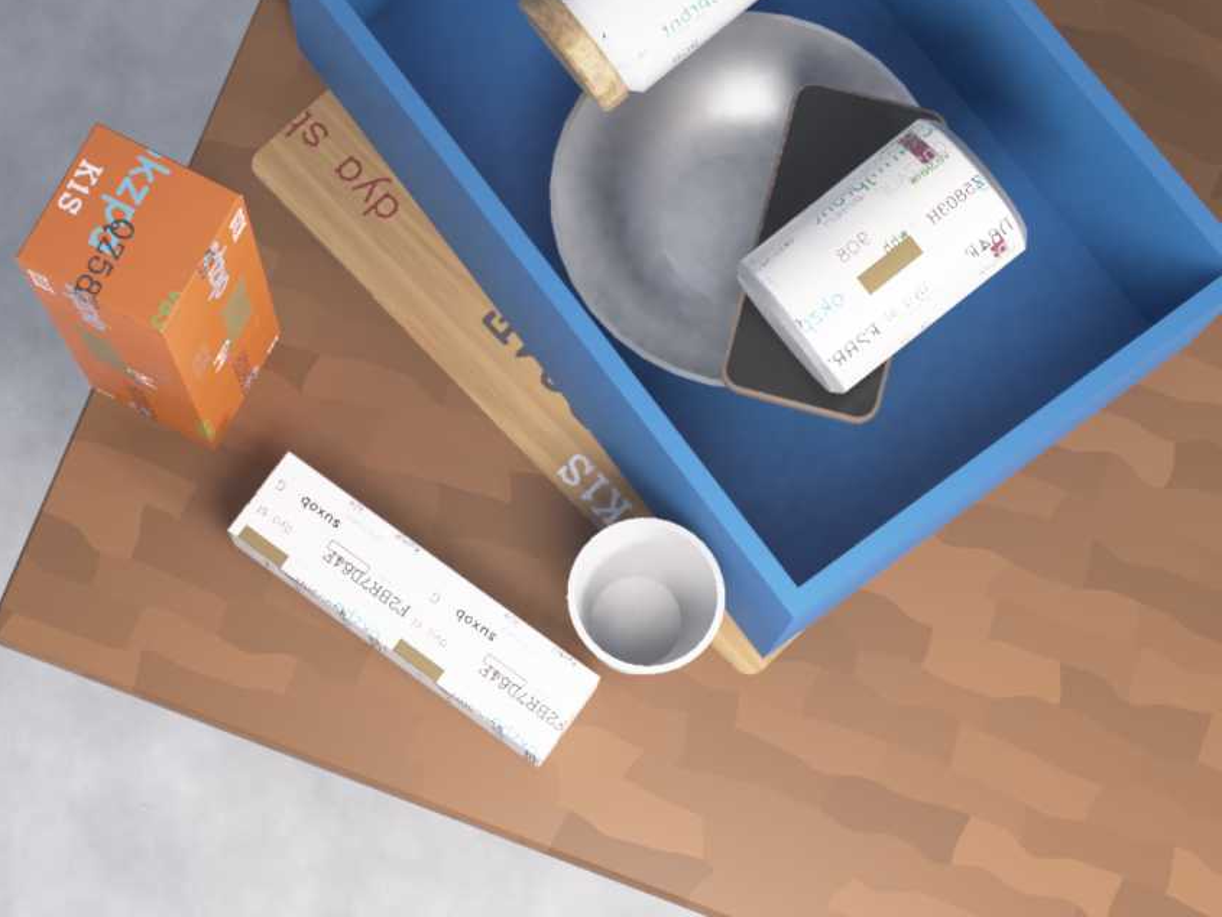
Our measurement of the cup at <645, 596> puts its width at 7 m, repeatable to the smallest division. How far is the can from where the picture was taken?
About 108 cm.

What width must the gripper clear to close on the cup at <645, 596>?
It looks closer to 7 cm, so I'd double-check that 7 m.

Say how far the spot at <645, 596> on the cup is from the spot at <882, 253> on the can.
About 21 cm.

